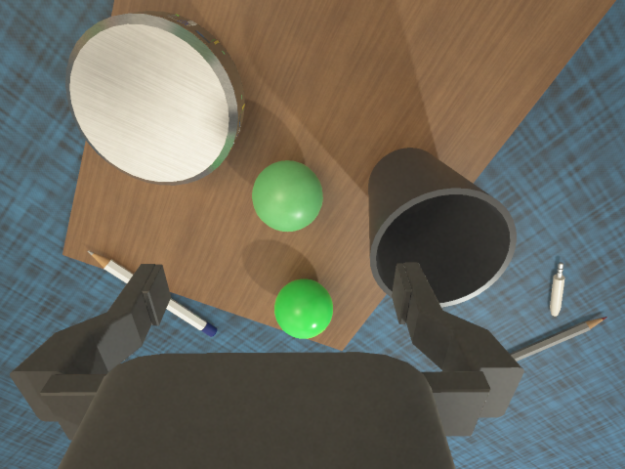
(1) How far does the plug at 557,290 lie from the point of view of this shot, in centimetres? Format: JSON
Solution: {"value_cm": 30.1}
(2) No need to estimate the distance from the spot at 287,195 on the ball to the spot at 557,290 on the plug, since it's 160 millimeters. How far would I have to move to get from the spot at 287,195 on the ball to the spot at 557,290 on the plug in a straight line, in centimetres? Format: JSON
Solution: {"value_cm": 16}
